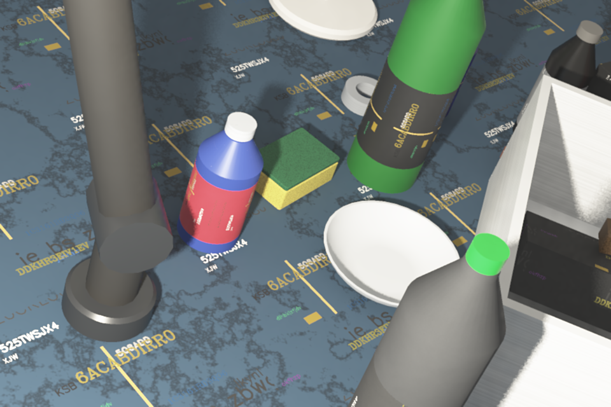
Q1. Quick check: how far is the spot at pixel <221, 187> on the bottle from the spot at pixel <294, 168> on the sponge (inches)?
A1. 6.5 in

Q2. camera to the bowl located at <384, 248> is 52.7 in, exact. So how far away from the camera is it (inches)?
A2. That's given as 52.7 in.

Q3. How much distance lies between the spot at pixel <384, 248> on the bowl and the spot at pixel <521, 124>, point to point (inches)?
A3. Straight line: 8.9 in.

